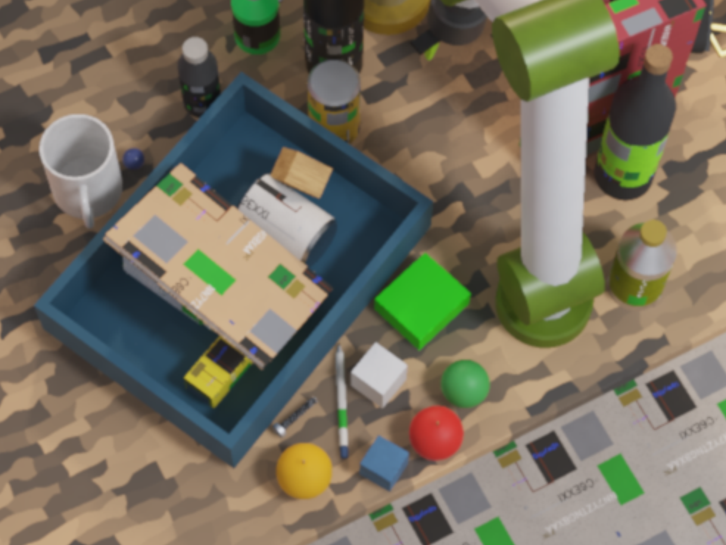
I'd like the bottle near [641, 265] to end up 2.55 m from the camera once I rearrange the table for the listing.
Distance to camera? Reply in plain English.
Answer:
Somewhere near 2.29 m.
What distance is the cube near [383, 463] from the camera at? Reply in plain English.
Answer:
Looks like 2.27 m.
